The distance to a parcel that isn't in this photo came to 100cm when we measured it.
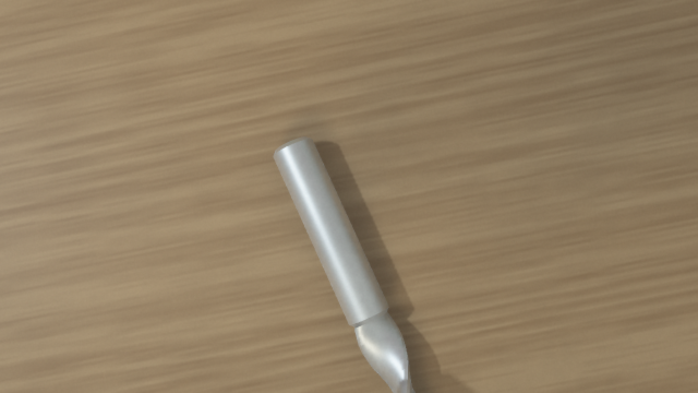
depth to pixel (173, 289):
20.1cm.
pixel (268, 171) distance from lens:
20.2cm.
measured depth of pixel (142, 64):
20.6cm.
